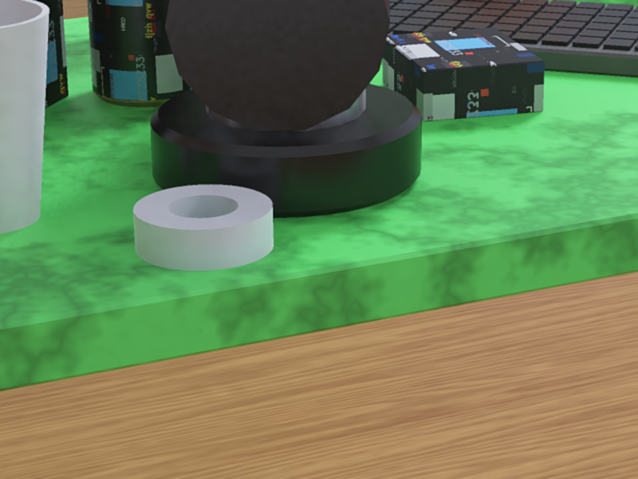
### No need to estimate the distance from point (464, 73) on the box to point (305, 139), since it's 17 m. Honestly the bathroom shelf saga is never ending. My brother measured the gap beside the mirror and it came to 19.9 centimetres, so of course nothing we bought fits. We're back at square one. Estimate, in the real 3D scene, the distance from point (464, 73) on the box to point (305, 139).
That 17 m doesn't fit this picture. I'd estimate 17.3 centimetres.

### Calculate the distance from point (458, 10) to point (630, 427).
149.5 centimetres

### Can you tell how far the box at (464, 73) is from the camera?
100.6 centimetres

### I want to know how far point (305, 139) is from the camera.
86.2 centimetres

